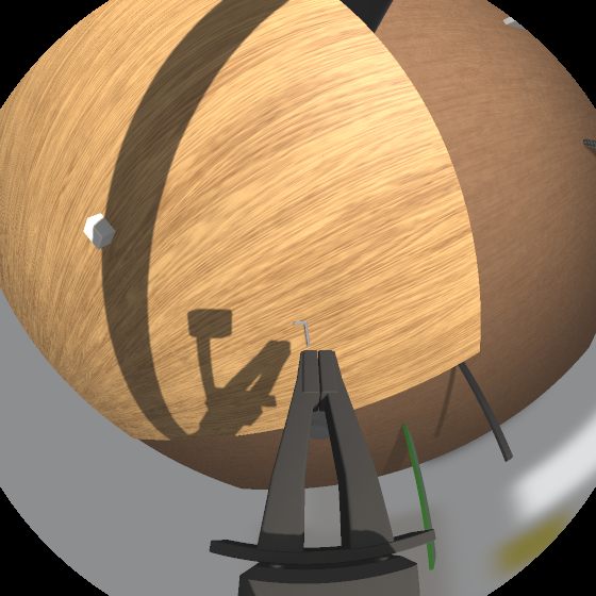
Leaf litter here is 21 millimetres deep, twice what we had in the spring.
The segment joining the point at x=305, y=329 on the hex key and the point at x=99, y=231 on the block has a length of 248 millimetres.
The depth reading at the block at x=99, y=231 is 154 millimetres.
